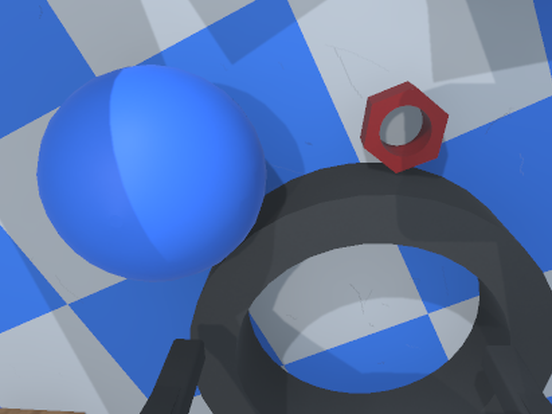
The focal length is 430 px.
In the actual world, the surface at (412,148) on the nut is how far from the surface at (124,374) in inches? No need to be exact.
approx. 5 inches
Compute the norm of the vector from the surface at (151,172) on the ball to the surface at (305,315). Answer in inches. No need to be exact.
approx. 3 inches
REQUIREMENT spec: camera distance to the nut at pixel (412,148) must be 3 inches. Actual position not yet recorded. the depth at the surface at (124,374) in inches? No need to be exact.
approx. 6 inches
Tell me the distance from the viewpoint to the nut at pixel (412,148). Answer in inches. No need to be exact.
approx. 4 inches
